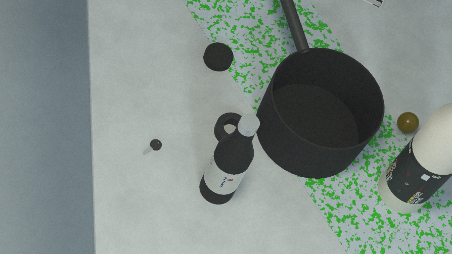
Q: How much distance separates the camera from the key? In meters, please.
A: 1.59 meters
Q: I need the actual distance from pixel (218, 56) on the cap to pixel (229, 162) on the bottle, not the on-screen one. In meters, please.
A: 0.31 meters
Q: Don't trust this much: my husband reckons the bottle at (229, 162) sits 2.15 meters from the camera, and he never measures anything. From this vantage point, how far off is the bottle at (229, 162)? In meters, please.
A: 1.45 meters
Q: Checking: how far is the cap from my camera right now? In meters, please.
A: 1.69 meters
